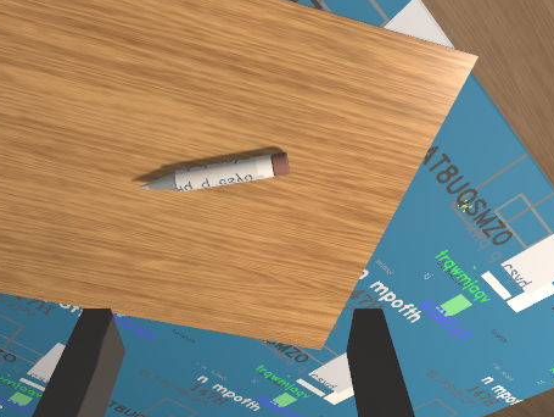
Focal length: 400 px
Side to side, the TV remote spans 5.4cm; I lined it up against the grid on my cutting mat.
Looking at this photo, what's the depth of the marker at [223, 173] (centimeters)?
29.6cm

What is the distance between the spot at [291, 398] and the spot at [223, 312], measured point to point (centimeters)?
17cm

